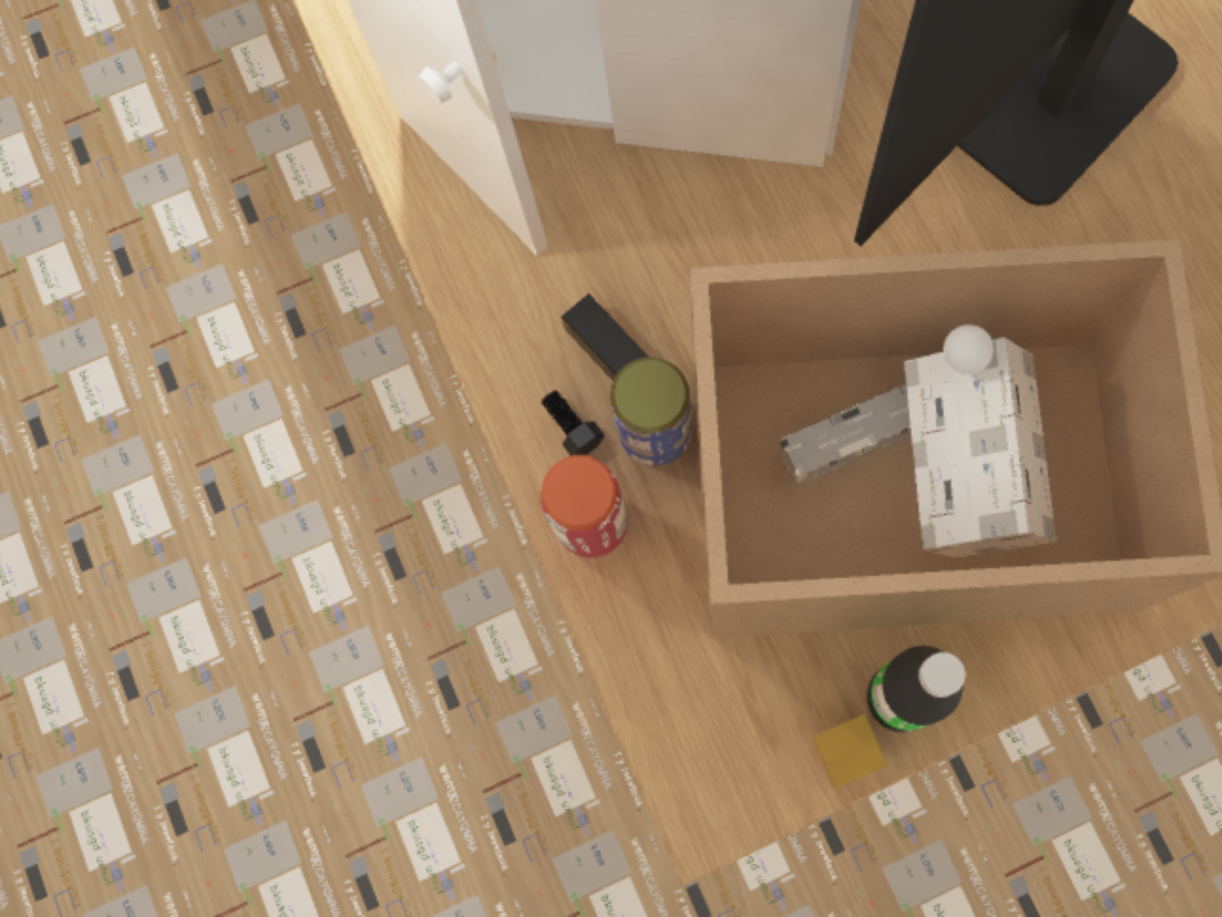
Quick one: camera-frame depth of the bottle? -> about 1.042 m
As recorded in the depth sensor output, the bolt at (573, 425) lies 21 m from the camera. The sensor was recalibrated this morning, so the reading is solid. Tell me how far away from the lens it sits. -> It looks closer to 1.262 m, so I'd double-check that 21 m.
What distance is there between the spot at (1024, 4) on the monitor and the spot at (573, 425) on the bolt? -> about 0.52 m
